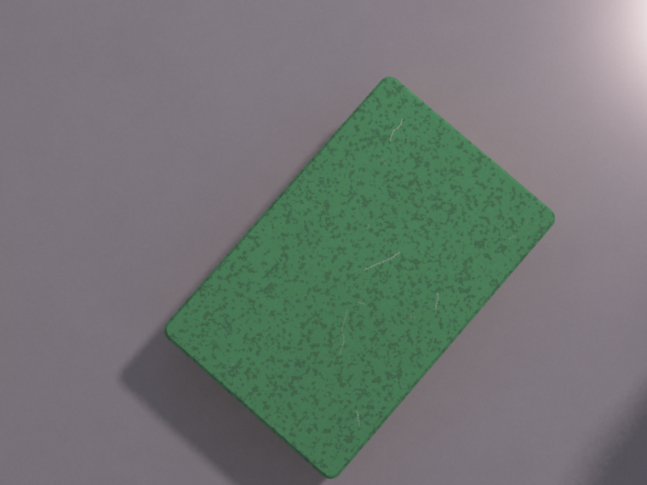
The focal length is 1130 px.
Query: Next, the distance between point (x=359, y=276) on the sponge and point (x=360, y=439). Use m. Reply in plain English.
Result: Around 0.05 m, point to point.
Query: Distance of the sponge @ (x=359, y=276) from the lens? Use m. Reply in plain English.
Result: 0.356 m or so.
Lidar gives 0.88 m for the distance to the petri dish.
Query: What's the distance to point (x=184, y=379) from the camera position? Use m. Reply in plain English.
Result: Roughly 0.382 m.
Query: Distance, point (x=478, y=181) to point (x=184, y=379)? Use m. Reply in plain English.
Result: About 0.118 m.
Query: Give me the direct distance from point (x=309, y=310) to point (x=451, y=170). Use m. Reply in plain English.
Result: My estimate is 0.063 m.
